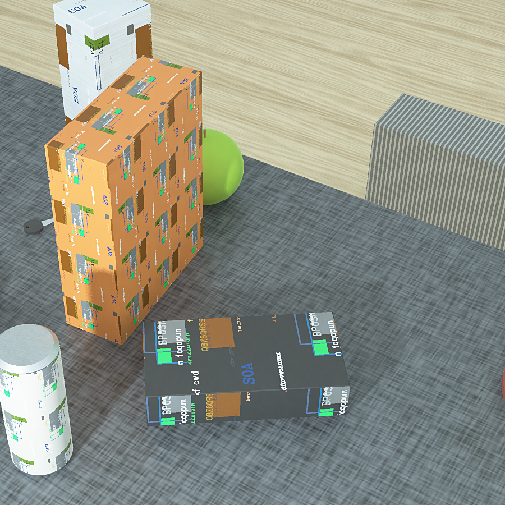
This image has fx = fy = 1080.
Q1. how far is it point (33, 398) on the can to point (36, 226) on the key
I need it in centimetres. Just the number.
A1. 34.1

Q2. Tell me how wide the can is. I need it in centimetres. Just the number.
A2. 5.2

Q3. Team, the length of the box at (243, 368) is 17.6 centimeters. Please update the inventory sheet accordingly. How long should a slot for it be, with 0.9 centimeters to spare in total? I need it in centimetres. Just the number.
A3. 18.5

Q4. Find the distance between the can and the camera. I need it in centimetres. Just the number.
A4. 85

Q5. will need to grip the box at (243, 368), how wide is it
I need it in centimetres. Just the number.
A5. 9.8

